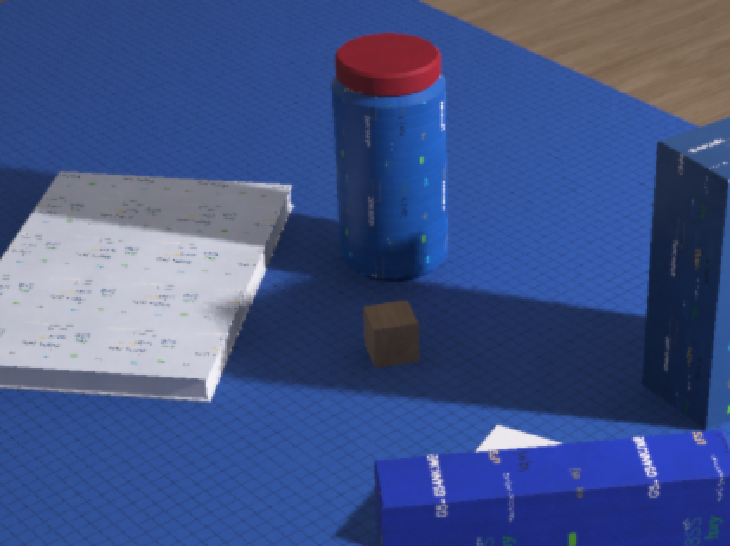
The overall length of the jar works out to 155 mm.
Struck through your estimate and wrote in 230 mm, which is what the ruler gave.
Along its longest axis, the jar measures 230 mm.
